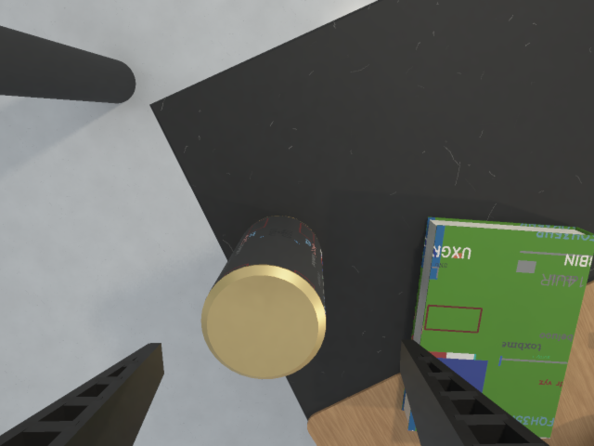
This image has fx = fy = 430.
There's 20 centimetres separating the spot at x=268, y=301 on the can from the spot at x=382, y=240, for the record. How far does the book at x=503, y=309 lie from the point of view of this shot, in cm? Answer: 44 centimetres
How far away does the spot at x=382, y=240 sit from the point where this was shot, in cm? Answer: 46 centimetres
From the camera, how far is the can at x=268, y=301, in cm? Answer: 30 centimetres
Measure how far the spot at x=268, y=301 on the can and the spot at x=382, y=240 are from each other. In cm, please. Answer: 20 centimetres
